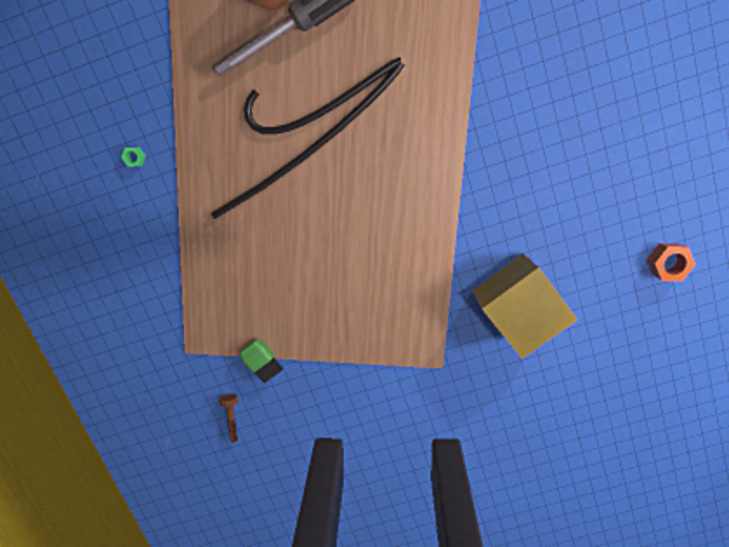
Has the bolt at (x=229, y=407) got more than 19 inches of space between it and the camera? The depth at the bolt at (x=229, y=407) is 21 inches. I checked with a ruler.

yes

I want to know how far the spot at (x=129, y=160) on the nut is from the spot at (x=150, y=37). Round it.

4 inches

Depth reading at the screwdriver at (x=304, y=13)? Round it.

17 inches

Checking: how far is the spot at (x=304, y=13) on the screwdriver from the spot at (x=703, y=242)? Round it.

16 inches

